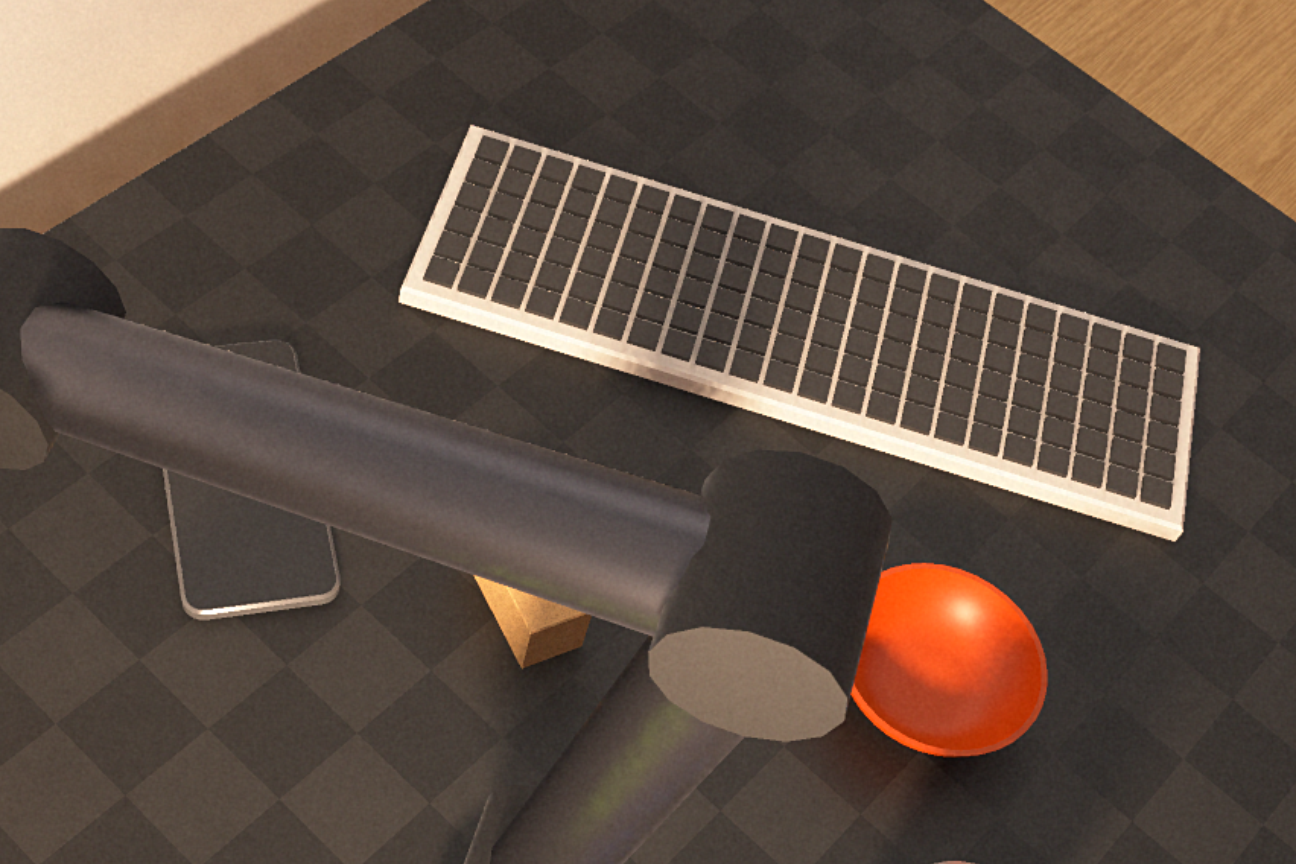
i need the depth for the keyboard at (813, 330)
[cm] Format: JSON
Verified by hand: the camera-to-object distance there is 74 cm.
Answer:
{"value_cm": 74}
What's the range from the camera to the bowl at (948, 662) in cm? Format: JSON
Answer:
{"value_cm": 67.4}
